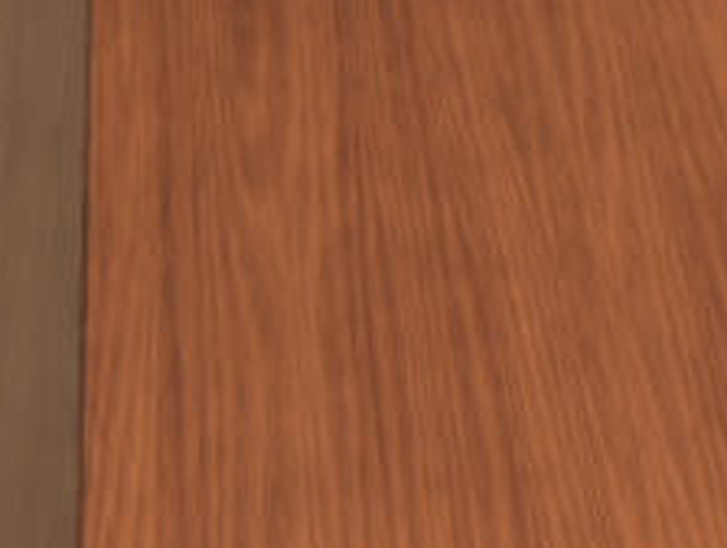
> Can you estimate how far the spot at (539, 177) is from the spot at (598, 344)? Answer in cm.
Estimated: 5.1 cm.
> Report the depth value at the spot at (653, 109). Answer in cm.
Depth: 42.1 cm.
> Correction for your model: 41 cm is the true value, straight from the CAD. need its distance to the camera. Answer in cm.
Based on your figure, 41 cm.
